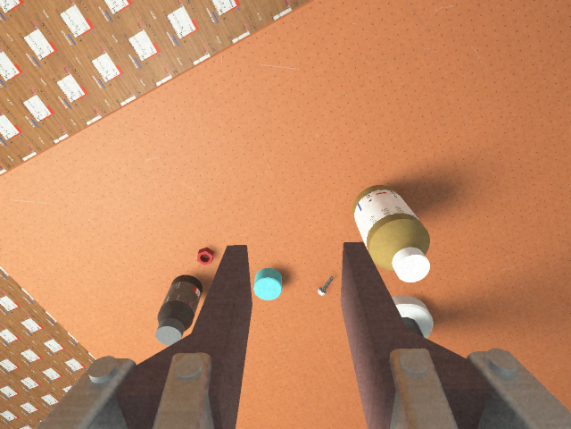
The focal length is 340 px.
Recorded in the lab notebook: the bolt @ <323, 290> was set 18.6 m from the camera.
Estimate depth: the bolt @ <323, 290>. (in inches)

That 18.6 m doesn't fit this picture. I'd estimate 18.6 inches.

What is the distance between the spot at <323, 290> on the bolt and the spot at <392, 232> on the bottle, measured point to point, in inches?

It's about 6.9 inches.

